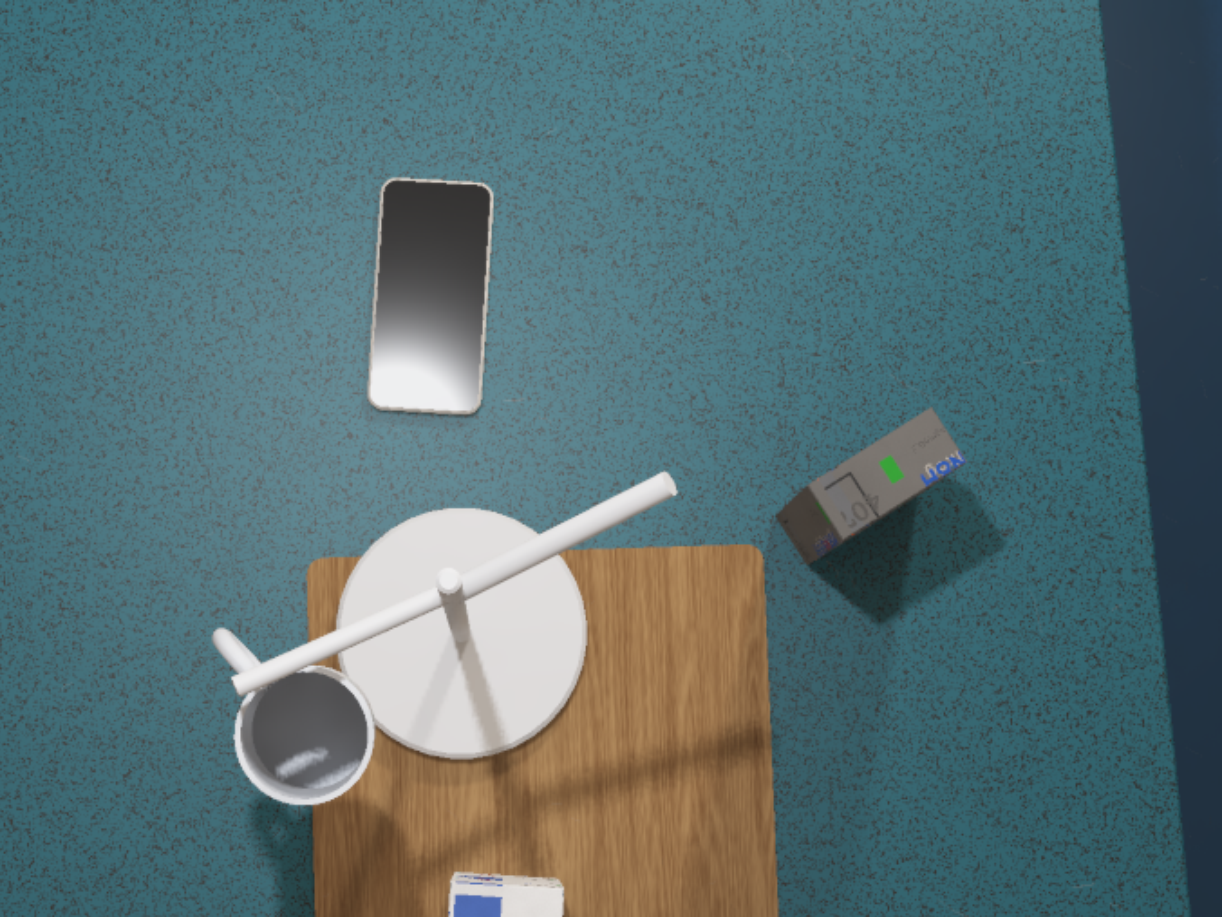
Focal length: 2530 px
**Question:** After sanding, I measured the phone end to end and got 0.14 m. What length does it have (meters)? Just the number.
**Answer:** 0.14

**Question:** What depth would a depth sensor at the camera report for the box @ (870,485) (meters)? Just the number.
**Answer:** 1.36

